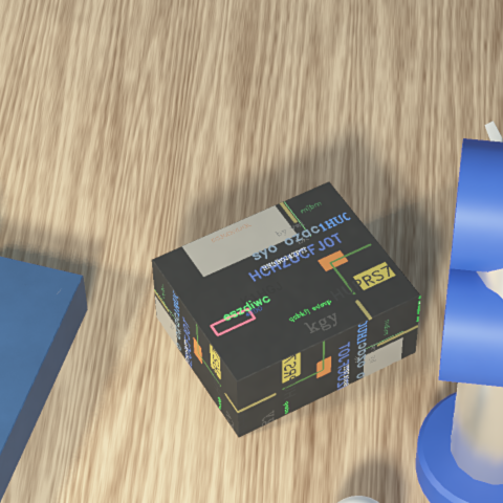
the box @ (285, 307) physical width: 20cm
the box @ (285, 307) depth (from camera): 154cm
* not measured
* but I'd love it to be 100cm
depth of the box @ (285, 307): 154cm
